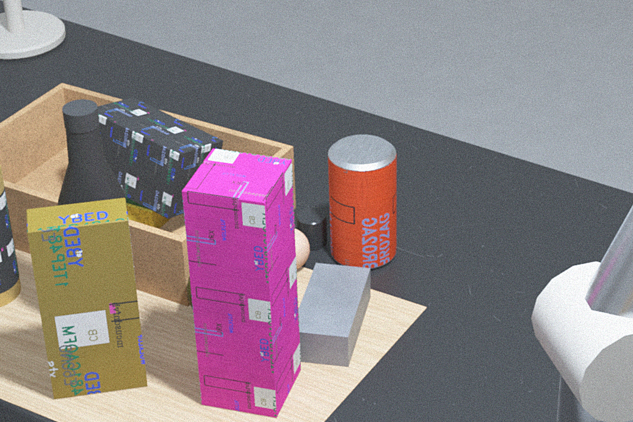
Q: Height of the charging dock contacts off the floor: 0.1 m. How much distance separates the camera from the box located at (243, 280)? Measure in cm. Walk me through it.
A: Physical size ≈ 23.2 cm
Opposite edges: (235, 152), (247, 412)
Size in the image = √((247 − 235)² + (412 − 152)²) = 260 px
Focal length ≈ 1500 px
Depth = focal length × physical size ÷ size in the image = 1500 × 23.2 ÷ 260 = 133.8 cm
